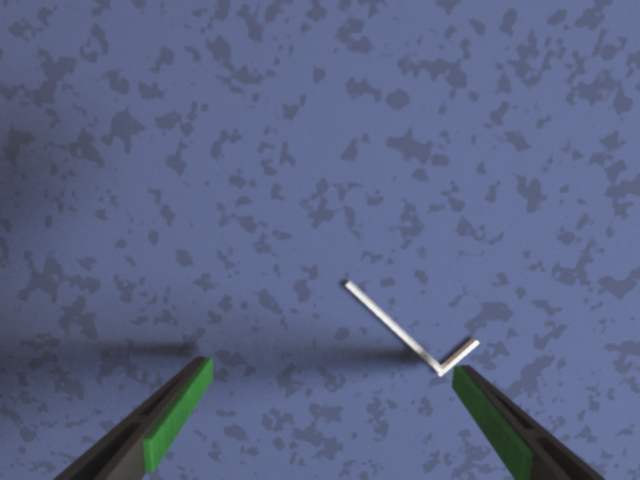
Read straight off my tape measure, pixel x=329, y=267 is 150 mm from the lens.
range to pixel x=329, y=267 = 150 mm
